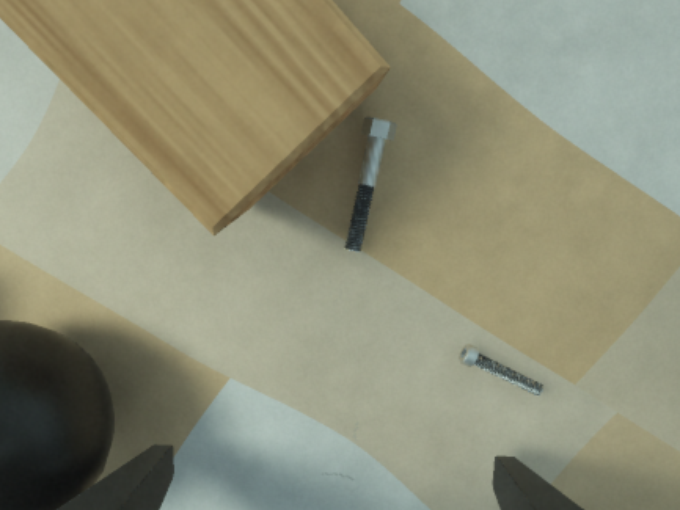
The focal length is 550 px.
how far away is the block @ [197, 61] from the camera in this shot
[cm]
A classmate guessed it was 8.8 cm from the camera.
About 10.2 centimetres.
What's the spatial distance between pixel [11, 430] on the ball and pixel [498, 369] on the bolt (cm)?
Estimated: 12.4 centimetres.
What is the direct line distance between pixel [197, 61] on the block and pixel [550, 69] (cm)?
It comes to 9.5 centimetres.
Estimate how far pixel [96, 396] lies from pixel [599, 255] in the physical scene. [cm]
It's about 14.1 centimetres.
